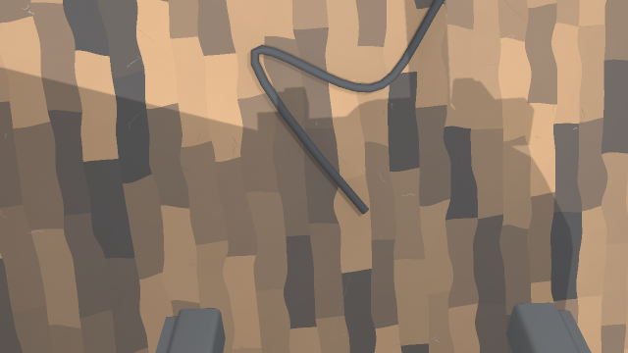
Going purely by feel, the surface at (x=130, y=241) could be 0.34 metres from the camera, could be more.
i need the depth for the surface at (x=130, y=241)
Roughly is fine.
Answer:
Approximately 0.39 metres.
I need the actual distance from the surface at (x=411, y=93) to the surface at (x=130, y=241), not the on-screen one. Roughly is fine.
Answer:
Approximately 0.23 metres.
